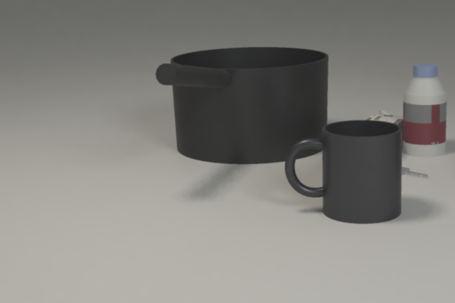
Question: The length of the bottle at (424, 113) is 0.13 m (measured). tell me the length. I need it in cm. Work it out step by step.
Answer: Actual size ≈ 13.0 cm (given)
There's nothing to calculate: the length is 13.0 cm.
